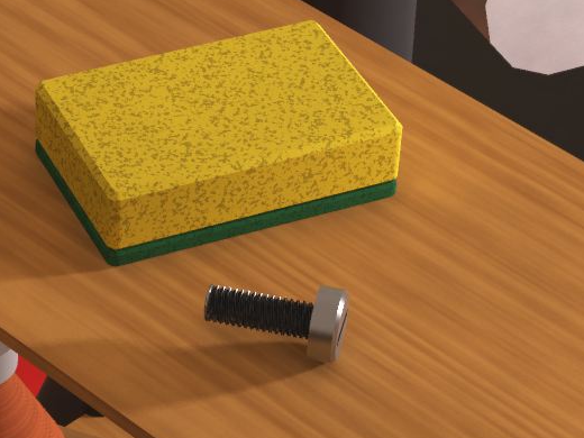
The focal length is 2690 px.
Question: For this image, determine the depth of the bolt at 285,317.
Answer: 809 mm.

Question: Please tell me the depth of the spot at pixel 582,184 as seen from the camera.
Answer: 891 mm.

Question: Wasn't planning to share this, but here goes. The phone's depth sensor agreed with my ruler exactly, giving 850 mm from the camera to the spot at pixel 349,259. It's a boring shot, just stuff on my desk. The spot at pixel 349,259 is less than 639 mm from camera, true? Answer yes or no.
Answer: No.

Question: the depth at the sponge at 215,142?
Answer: 846 mm.

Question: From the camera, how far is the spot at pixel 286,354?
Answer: 813 mm.

